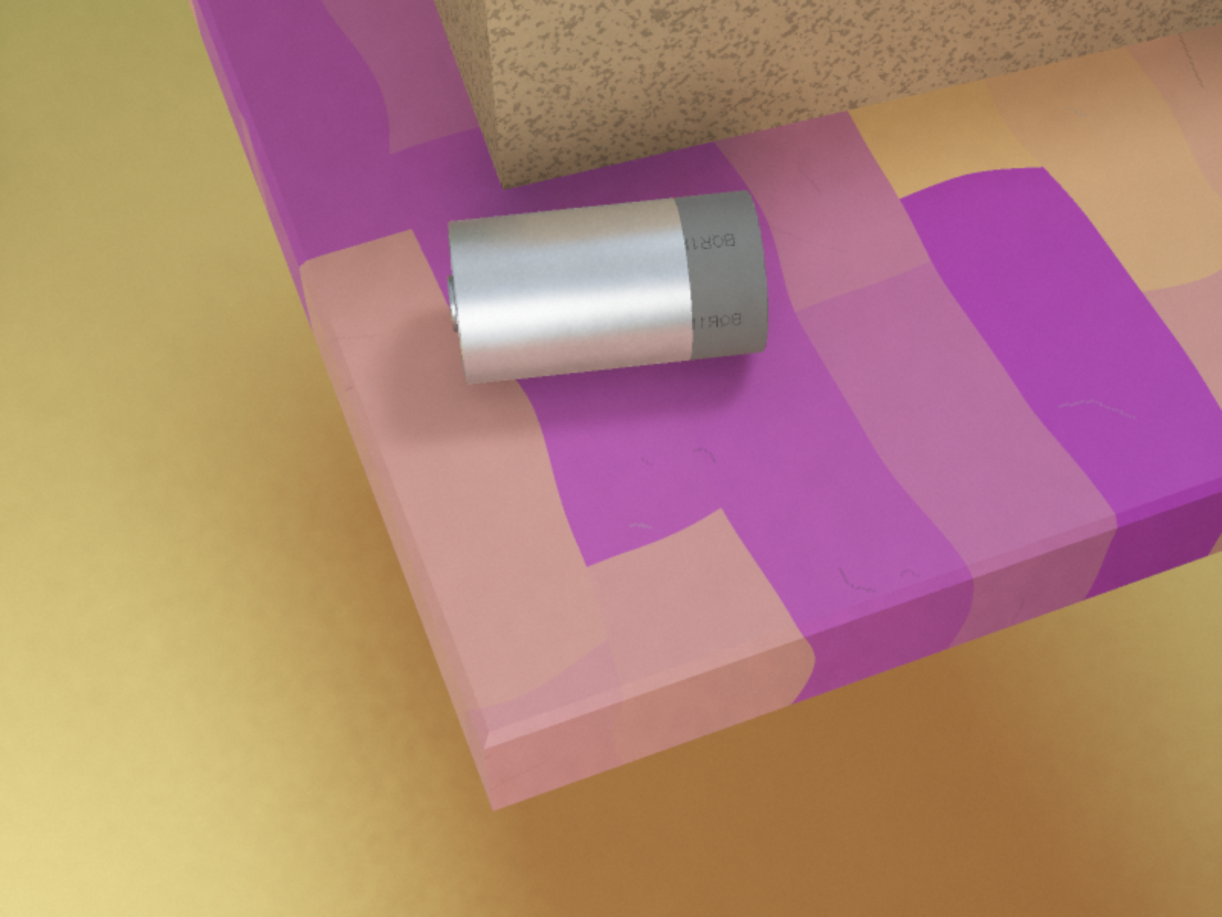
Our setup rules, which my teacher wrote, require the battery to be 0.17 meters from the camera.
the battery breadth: 0.03 meters
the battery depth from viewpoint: 0.37 meters
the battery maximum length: 0.06 meters
